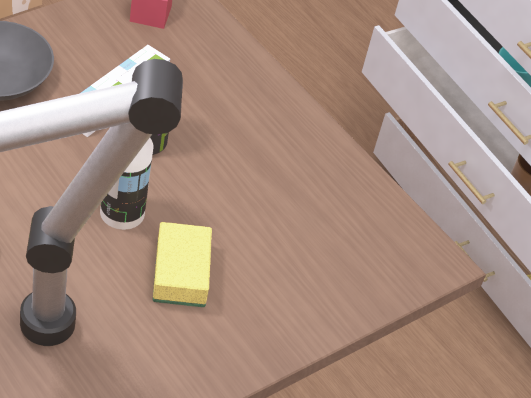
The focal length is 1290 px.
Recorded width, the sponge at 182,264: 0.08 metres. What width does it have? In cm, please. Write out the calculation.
Actual size = 8.0 cm (given)
No estimate is needed, so the answer is 8.0 cm.
